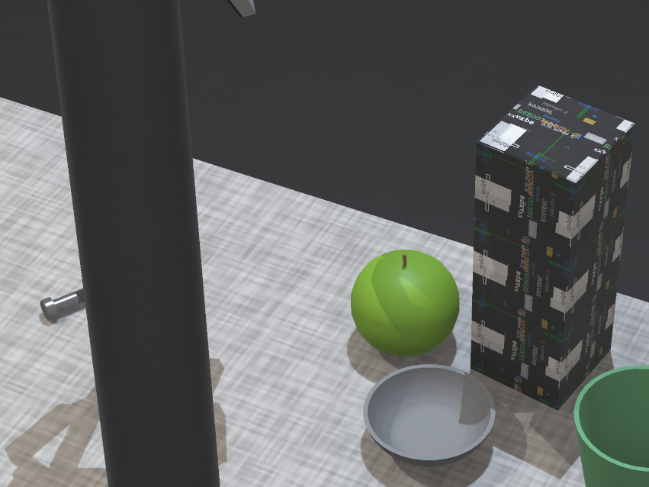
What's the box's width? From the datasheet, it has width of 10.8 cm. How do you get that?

Real size ≈ 10.8 cm (given)
So the width is 10.8 cm.
